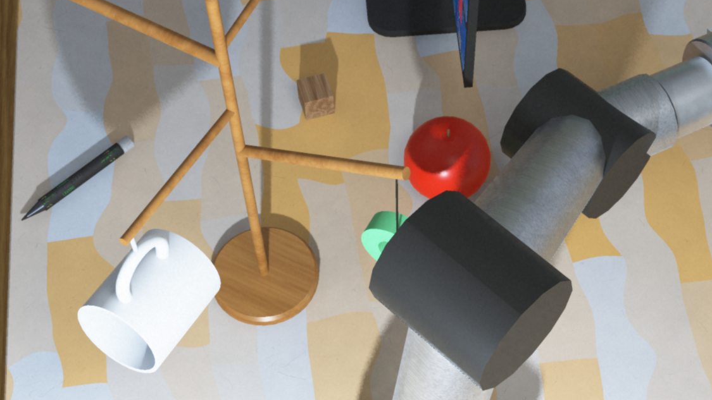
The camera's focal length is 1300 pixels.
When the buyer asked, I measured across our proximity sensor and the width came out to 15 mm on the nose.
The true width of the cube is 34 mm.
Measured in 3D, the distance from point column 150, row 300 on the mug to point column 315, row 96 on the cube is 399 mm.
